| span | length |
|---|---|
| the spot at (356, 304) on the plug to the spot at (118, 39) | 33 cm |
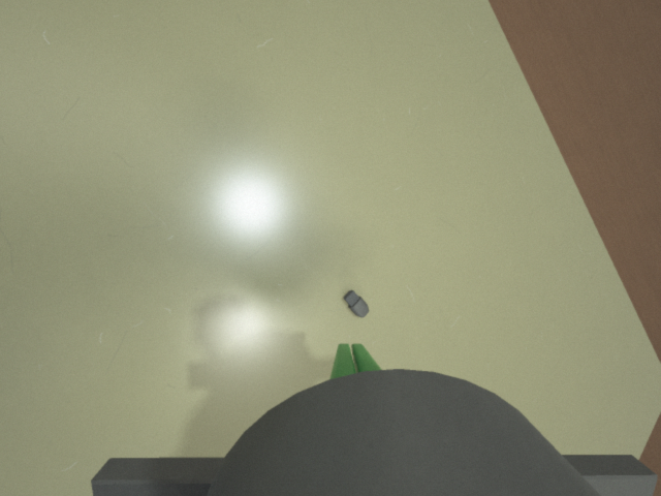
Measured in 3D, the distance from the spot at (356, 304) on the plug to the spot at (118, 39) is 33 cm.
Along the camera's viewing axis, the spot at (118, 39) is 22 cm out.
